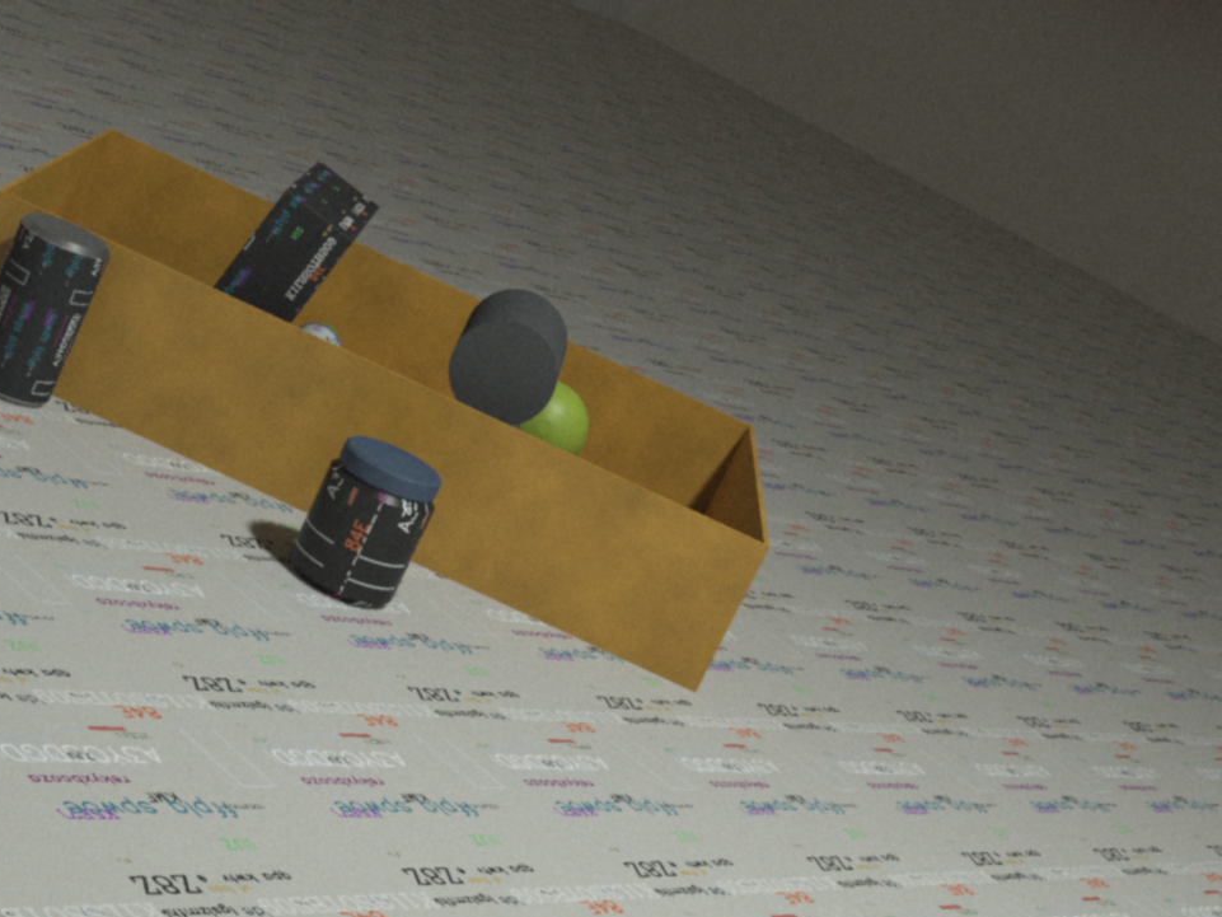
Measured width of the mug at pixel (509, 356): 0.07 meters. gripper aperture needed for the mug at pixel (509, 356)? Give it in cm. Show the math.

Actual size ≈ 7.0 cm (your figure)
There's nothing to calculate: the width is 7.0 cm.
